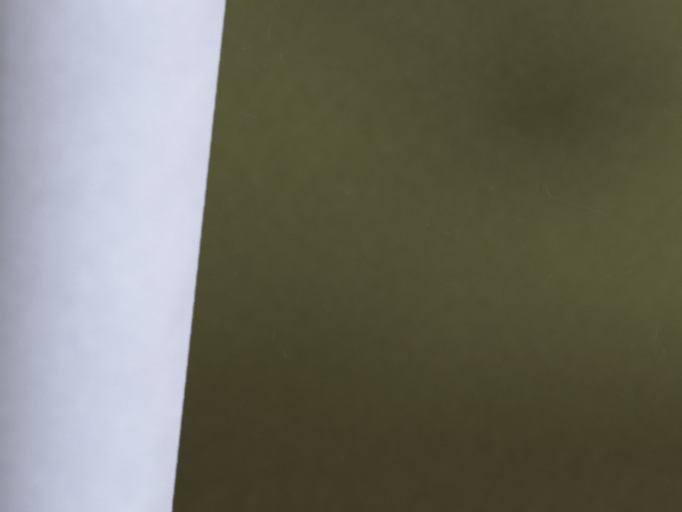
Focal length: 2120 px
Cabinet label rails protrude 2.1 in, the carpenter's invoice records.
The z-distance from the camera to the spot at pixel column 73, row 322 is 25 in.
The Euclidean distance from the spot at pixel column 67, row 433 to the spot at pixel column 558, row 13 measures 22 in.
